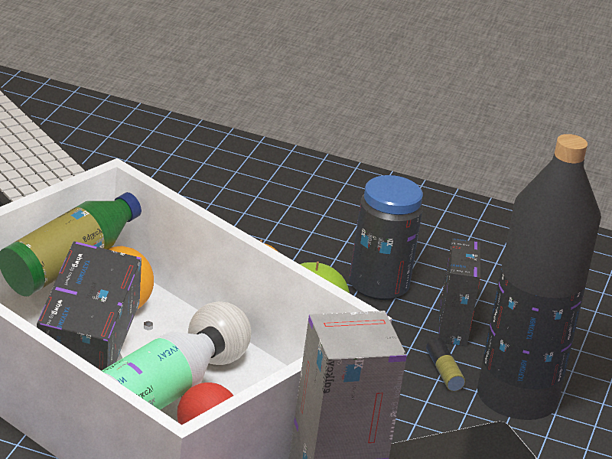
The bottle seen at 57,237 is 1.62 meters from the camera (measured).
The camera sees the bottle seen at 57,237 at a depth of 1.62 meters.
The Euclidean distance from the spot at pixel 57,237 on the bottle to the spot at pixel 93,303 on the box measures 0.1 meters.
